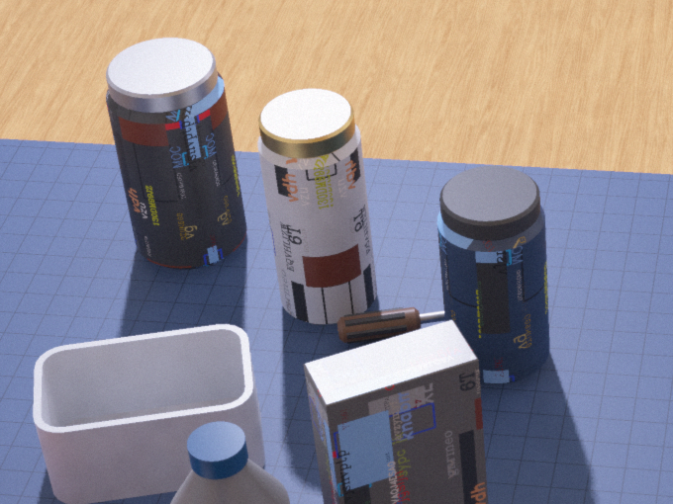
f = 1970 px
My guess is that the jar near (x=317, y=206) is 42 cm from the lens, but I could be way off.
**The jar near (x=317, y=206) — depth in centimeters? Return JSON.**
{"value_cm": 126.3}

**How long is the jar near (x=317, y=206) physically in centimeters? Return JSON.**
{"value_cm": 15.9}

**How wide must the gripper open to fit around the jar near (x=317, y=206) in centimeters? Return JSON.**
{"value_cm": 6.5}

